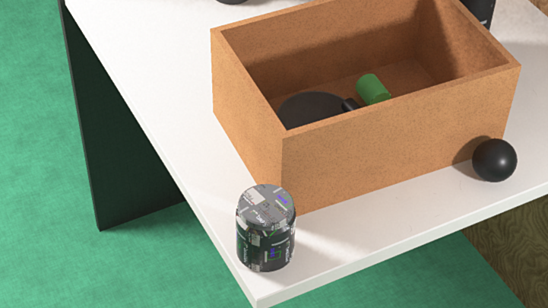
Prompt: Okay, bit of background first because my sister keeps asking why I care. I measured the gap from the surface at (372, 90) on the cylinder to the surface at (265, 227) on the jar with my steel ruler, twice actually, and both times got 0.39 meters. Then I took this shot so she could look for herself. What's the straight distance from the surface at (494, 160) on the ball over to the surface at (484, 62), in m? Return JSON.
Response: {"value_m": 0.16}

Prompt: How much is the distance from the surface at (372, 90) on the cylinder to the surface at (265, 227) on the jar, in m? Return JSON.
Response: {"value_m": 0.39}

